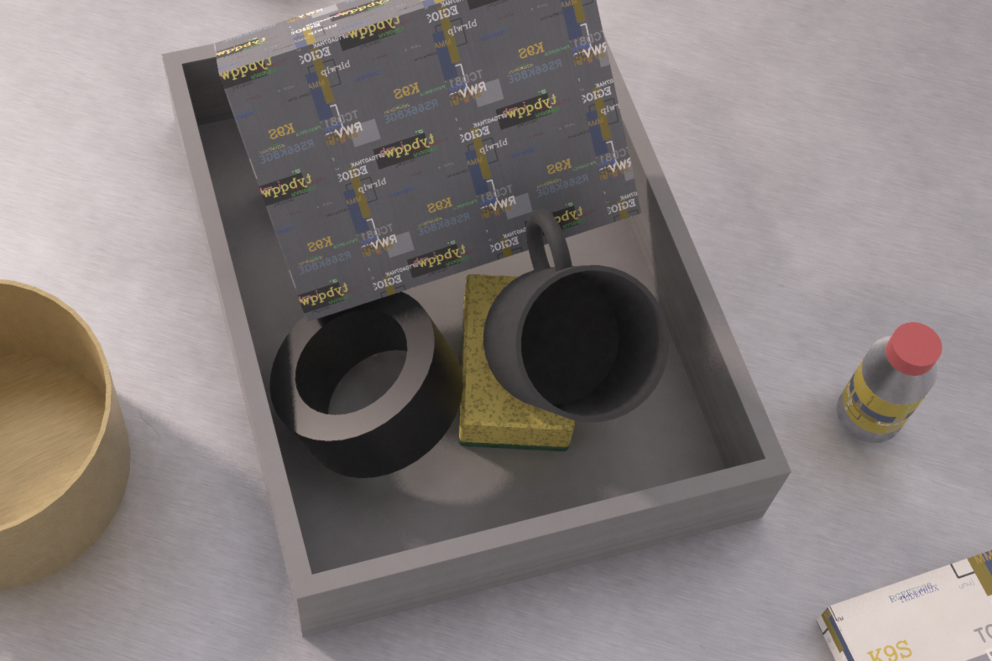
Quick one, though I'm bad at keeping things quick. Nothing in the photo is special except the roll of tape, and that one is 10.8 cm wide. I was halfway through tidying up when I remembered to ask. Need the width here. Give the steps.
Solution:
True span ≈ 10.8 cm, as given
No estimate is needed, so the answer is 10.8 cm.
